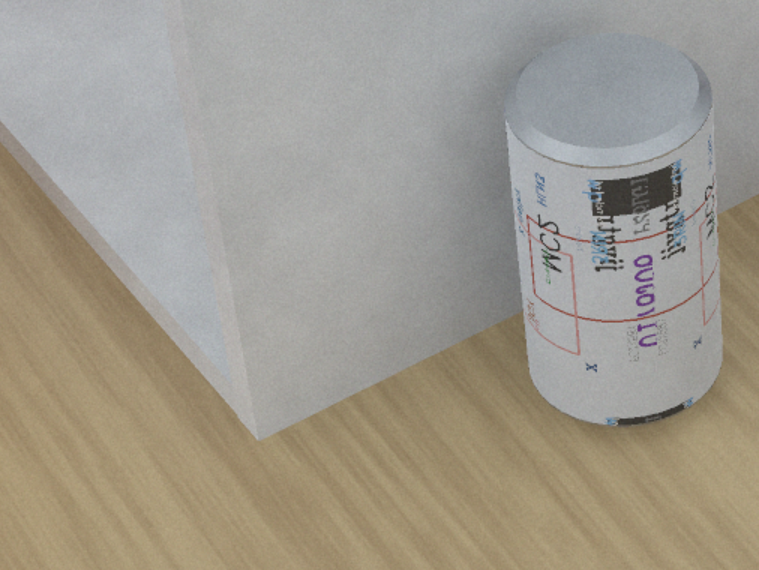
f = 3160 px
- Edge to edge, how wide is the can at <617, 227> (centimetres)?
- Approximately 6.4 centimetres
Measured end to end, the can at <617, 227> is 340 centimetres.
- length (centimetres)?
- It looks closer to 13.3 centimetres, so I'd double-check that 340 centimetres.
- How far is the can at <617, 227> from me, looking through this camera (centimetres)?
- Approximately 99.2 centimetres
